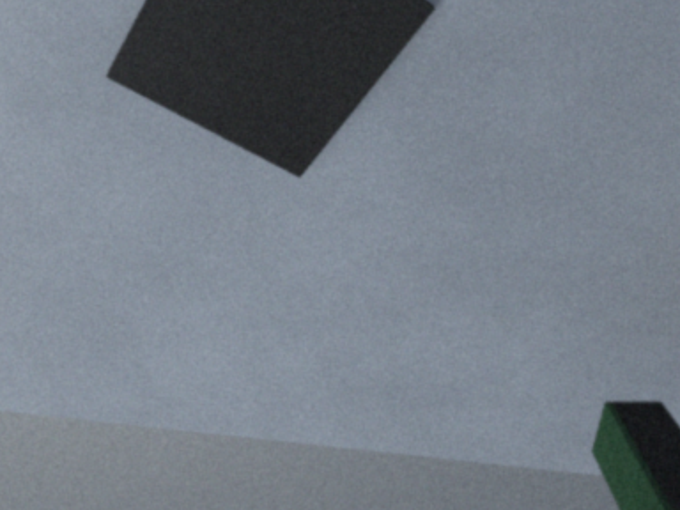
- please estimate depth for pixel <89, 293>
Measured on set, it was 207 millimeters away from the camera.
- 207 millimeters
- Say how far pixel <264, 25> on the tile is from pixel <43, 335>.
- 124 millimeters
